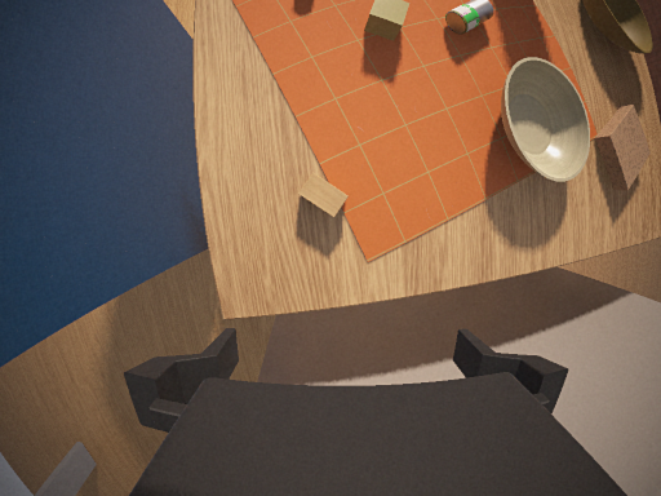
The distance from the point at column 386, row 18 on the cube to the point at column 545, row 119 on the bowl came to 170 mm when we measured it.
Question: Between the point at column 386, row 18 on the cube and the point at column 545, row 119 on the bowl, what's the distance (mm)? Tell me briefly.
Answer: That's given as 170 mm.

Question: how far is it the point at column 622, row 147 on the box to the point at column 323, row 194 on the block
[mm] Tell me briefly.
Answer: 330 mm

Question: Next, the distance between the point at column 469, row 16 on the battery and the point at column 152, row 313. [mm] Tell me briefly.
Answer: It comes to 1221 mm.

